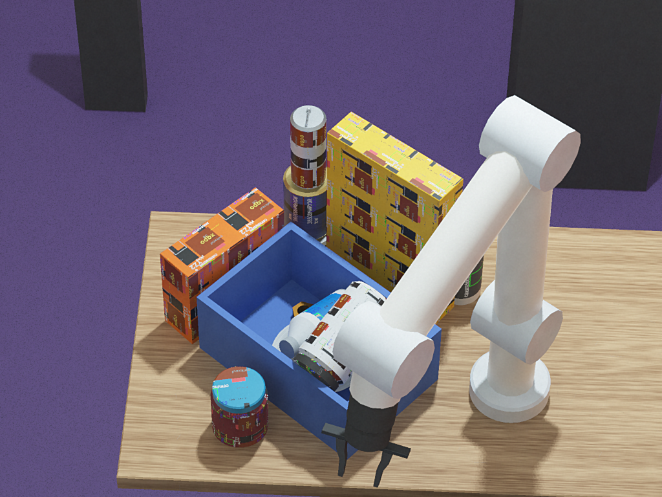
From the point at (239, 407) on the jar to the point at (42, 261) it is 1.5 meters.
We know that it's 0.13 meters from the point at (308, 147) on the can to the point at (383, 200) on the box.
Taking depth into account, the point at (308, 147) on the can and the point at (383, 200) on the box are 0.13 meters apart.
